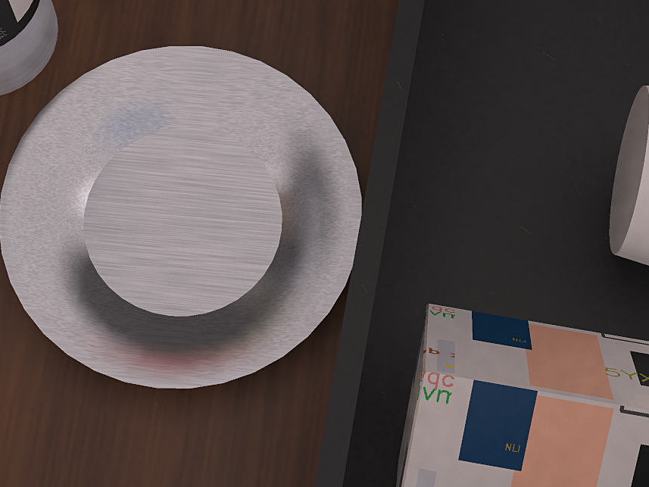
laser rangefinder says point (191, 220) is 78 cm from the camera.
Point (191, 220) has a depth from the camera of 78 cm.
